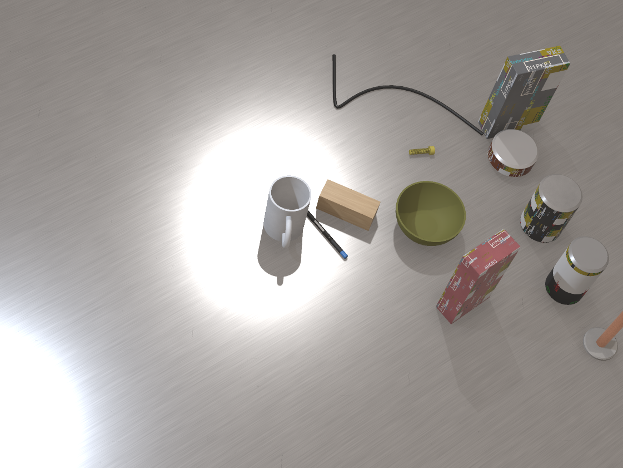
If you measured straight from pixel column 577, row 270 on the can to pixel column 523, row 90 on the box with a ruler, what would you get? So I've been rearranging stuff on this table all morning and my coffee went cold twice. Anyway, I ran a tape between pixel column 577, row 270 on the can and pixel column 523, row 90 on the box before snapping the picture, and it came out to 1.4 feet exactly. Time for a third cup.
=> It's 1.4 feet, as stated.
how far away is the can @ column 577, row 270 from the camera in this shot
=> The depth is 6.9 feet.
